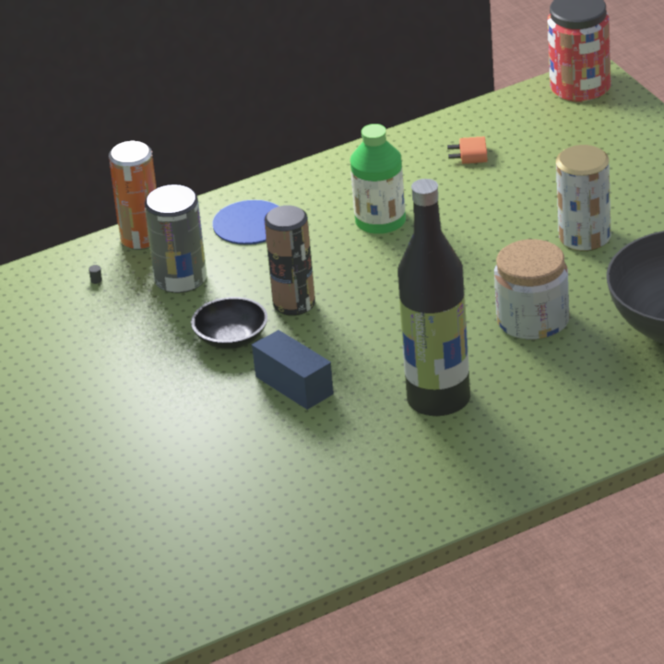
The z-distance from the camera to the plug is 4.28 m.
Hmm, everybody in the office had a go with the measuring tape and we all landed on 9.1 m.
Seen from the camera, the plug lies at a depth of 9.1 m.
